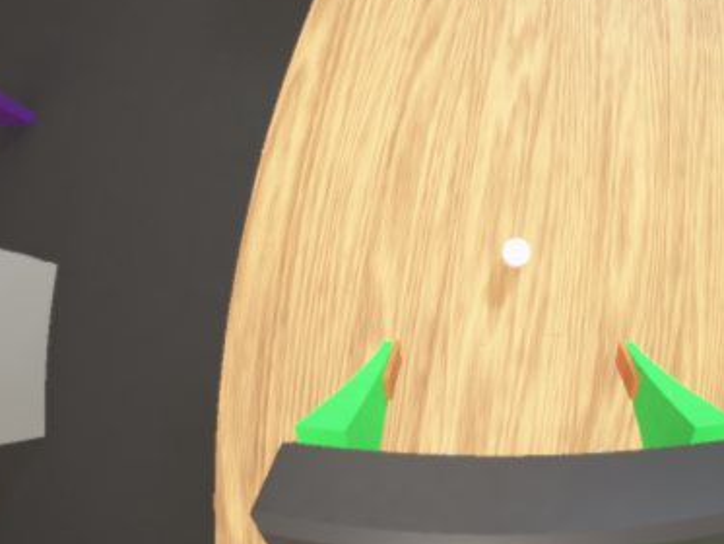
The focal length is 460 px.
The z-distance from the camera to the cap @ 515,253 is 27.2 centimeters.
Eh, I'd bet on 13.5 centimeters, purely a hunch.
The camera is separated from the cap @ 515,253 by 27.2 centimeters.
